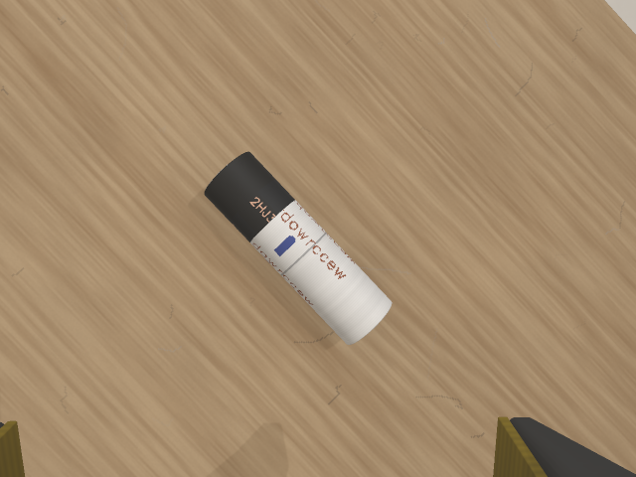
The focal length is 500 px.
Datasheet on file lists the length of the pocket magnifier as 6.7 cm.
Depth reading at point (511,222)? 18.9 cm.
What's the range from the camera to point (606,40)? 19.7 cm.
